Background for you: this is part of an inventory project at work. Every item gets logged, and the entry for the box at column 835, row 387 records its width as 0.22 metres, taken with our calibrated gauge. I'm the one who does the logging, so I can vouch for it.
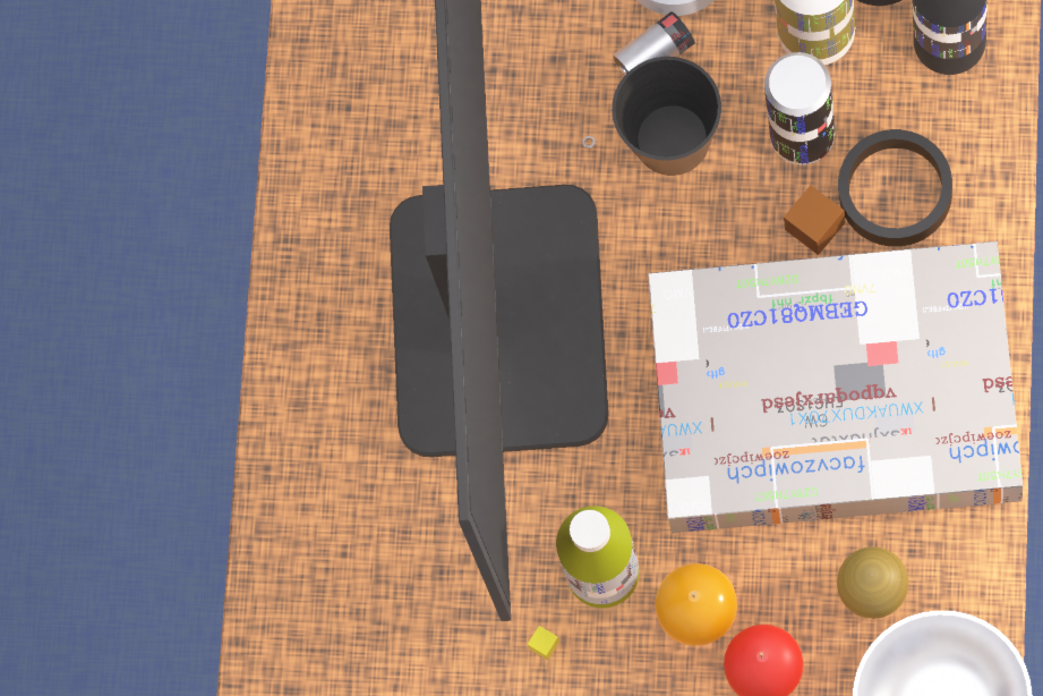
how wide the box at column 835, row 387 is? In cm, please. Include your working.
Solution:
True size ≈ 22.0 cm (as stated)
No estimate is needed, so the answer is 22.0 cm.
